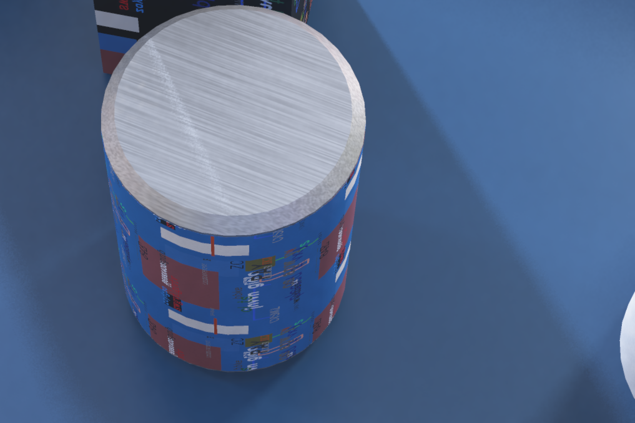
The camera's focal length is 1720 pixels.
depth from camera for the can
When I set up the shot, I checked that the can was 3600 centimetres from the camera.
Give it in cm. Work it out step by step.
3600 centimetres can't be right, so I'll go by the picture.
Physical span ≈ 7.3 cm
Endpoints: (108, 172), (355, 203)
Span in the image = √((355 - 108)² + (203 - 172)²) = 249 px
Depth = focal length × physical span / span in the image = 1720 × 7.3 / 249 = 50.4 cm
